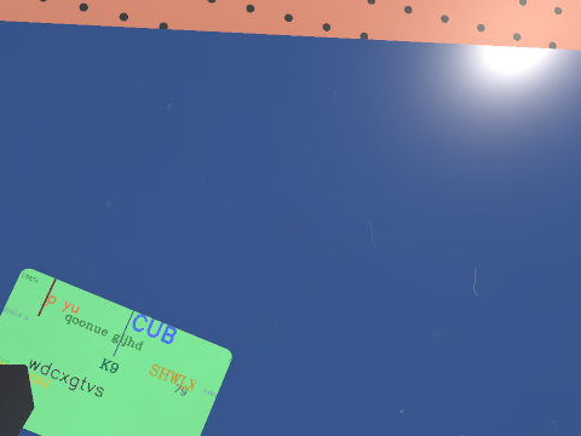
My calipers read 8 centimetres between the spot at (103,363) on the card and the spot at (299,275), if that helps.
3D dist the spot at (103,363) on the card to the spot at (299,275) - 8 centimetres
